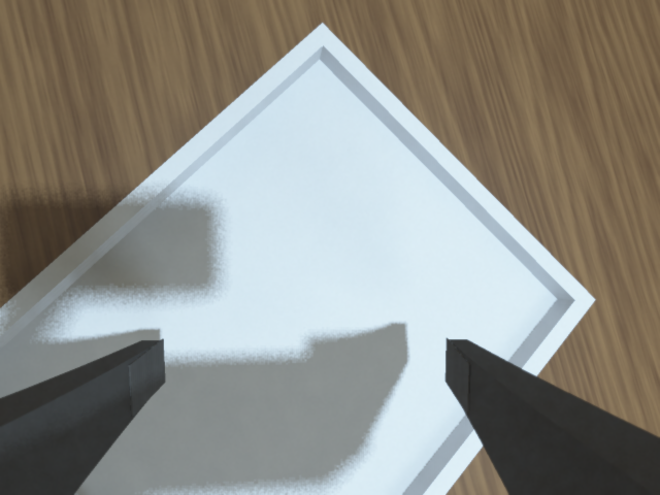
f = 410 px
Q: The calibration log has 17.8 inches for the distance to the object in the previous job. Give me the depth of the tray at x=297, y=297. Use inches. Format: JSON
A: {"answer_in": 7.4}
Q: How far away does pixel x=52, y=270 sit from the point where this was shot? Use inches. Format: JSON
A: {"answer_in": 6.3}
